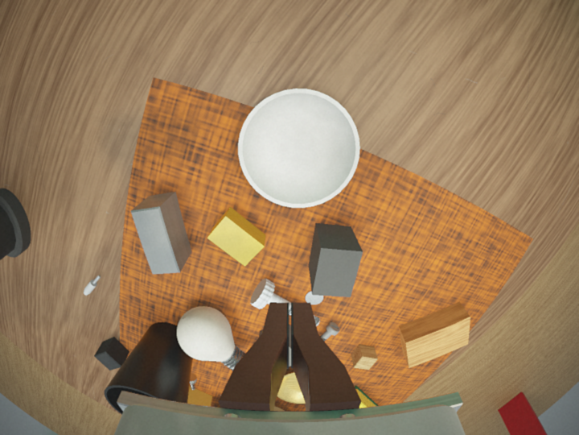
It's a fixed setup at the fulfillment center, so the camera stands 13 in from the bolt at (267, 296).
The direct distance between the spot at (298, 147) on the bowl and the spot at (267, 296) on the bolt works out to 6.7 in.
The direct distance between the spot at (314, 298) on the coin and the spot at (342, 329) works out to 3.1 in.
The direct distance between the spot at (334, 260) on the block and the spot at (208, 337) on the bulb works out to 7 in.
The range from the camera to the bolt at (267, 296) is 13 in.
